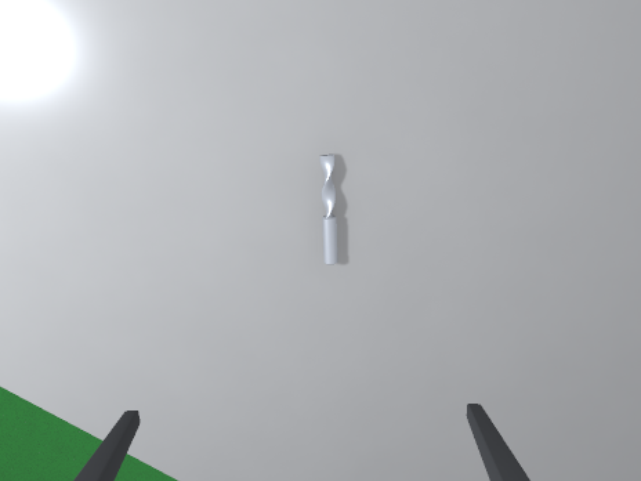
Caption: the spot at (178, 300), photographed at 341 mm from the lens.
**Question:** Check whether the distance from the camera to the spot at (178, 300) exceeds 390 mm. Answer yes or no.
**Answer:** no

